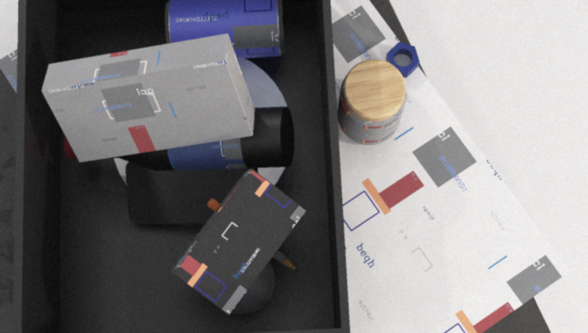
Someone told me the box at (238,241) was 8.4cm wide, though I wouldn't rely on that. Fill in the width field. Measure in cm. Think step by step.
Distance from the camera ≈ 103.9 cm
Opposite edges: (209, 219), (267, 262)
Size in pixels = √((267 - 209)² + (262 - 219)²) = 72 px
Focal length ≈ 1130 px
Physical size = distance from the camera · size in pixels / focal length = 103.9 · 72 / 1130 = 6.6 cm
